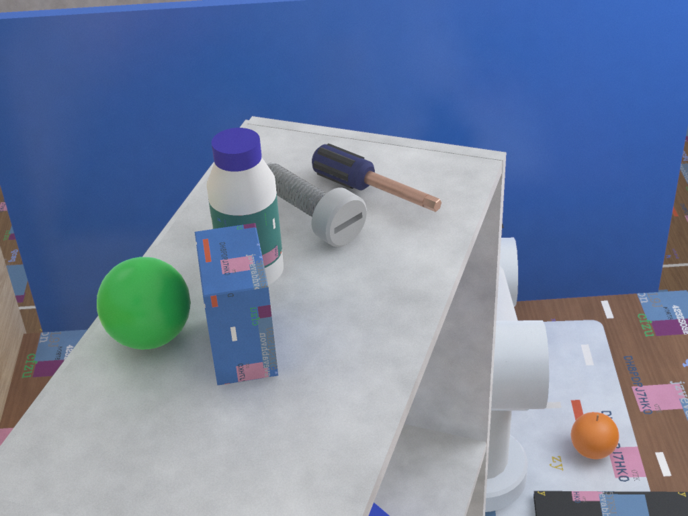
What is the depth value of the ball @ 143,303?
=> 0.646 metres, roughly.
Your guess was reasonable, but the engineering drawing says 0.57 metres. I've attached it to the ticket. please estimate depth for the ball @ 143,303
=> No need to estimate: it's 0.57 metres.
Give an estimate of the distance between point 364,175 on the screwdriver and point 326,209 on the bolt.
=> It comes to 0.063 metres.
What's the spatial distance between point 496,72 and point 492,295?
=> I get 0.653 metres.
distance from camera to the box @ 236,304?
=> Depth: 0.546 metres.
